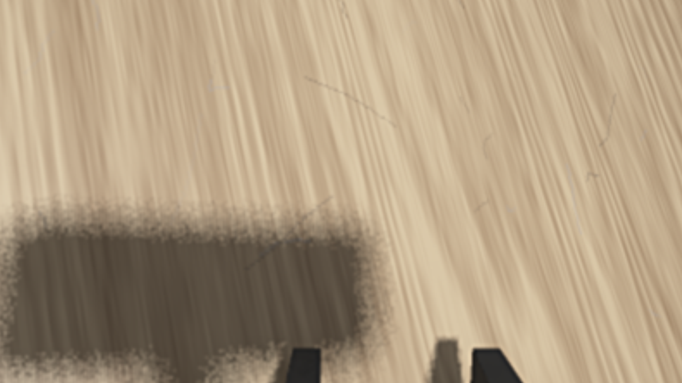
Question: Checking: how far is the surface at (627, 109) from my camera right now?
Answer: ~20.5 cm

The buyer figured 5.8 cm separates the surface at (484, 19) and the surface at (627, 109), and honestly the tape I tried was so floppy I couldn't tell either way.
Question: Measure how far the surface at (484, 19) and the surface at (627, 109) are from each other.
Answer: ~6 cm

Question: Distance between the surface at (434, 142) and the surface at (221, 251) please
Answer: ~6.8 cm

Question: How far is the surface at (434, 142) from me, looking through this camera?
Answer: ~16.7 cm

